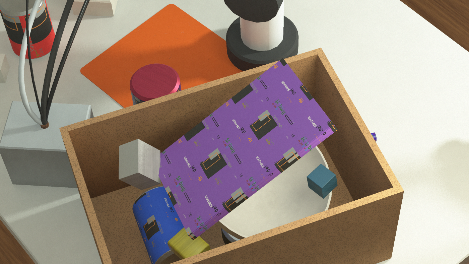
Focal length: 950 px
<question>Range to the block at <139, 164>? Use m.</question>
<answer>Its depth is about 1.24 meters.</answer>
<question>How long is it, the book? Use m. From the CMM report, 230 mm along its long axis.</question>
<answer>According to the information above, 0.23 meters.</answer>
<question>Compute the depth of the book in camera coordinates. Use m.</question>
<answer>1.24 meters.</answer>
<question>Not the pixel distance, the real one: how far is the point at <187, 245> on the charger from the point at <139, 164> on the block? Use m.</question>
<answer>Straight line: 0.12 meters.</answer>
